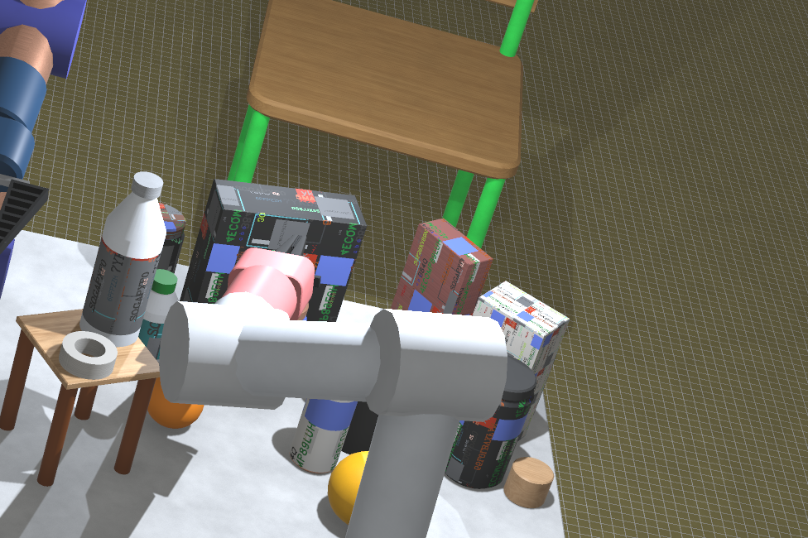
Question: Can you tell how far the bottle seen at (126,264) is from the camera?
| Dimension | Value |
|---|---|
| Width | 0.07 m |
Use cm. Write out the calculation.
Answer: True size: about 7.0 cm (your figure)
Edge pixels: (98, 250), (156, 265)
Size in the image = sqrt((156 - 98)^2 + (265 - 250)^2) = 60 px
Focal length: about 2550 px
Depth = focal length * true size / size in the image = 2550 * 7.0 / 60 = 297.5 cm
